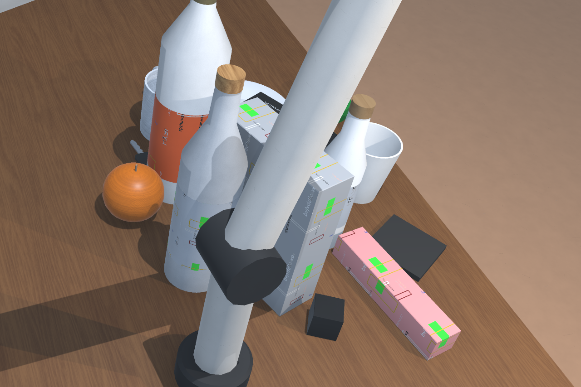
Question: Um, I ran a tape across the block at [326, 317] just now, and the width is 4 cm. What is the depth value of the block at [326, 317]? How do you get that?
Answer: Actual size = 4.0 cm (from the question)
Edge pixels: (309, 313), (343, 320)
Size in pixels = sqrt((343 - 309)^2 + (320 - 313)^2) = 35 px
Focal length: about 750 px
Depth = focal length * actual size / size in pixels = 750 * 4.0 / 35 = 85.7 cm
